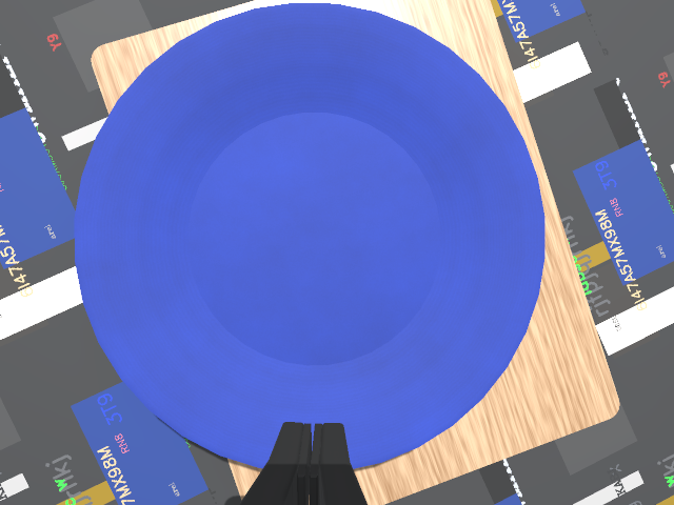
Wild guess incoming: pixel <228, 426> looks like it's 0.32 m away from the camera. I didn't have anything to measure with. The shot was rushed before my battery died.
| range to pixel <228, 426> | 0.28 m |
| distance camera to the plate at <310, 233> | 0.29 m |
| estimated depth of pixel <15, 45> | 0.29 m |
